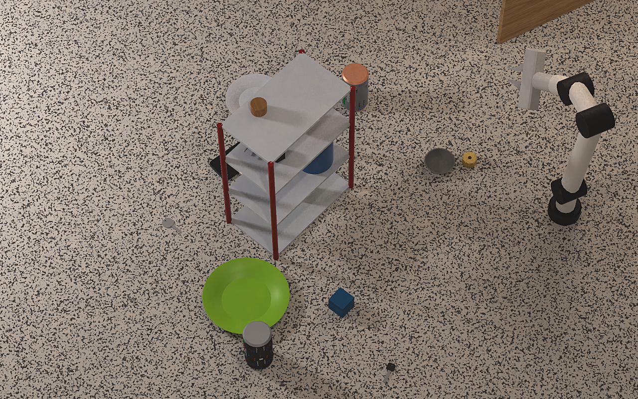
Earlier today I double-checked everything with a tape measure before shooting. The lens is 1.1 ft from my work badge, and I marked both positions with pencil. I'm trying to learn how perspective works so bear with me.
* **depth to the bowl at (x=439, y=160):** 14 ft
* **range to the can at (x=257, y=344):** 13 ft
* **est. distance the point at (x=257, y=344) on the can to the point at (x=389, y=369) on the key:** 1 ft
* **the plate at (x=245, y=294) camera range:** 13 ft
